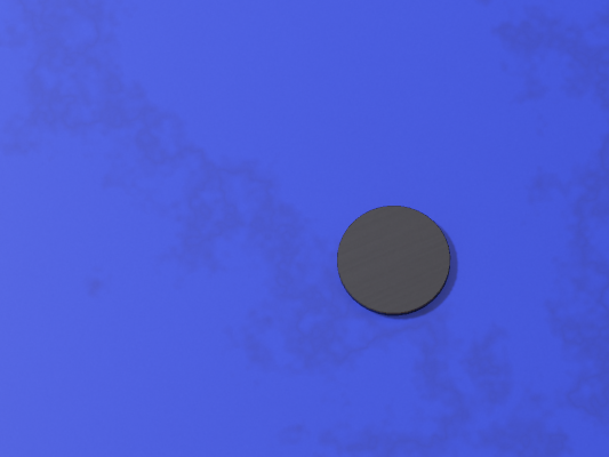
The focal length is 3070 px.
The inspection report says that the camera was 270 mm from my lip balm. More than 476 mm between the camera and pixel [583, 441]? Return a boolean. True
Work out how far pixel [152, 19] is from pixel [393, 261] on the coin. About 81 mm.
